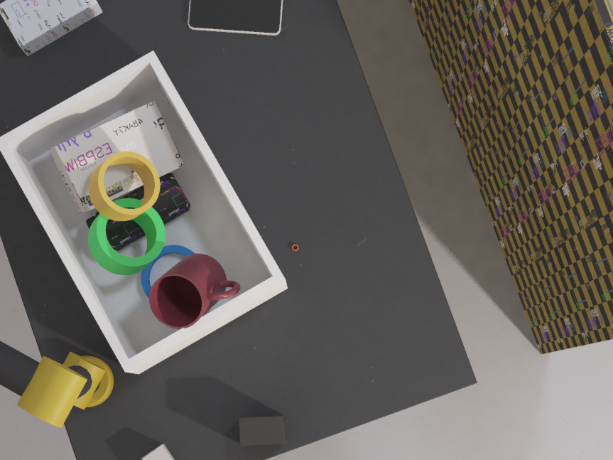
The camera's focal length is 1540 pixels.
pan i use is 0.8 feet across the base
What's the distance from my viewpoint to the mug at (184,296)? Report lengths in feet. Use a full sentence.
Relative to the camera, the mug at (184,296) sits at a depth of 7.4 feet.

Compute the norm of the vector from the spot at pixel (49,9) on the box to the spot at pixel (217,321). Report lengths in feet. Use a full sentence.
A string stretched from the spot at pixel (49,9) on the box to the spot at pixel (217,321) would measure 1.8 feet.

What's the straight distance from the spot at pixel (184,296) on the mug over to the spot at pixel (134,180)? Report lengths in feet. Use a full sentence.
The straight-line distance between the spot at pixel (184,296) on the mug and the spot at pixel (134,180) is 0.6 feet.

